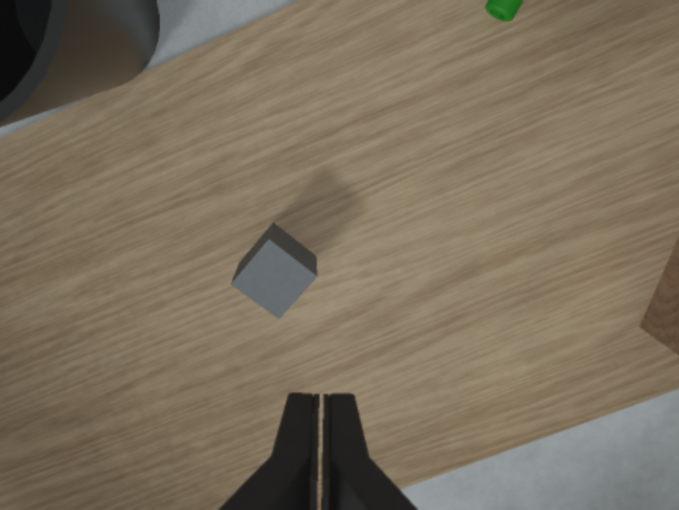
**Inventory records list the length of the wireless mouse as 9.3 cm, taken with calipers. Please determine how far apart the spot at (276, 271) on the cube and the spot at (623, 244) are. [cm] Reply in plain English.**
The segment joining the spot at (276, 271) on the cube and the spot at (623, 244) has a length of 17 cm.

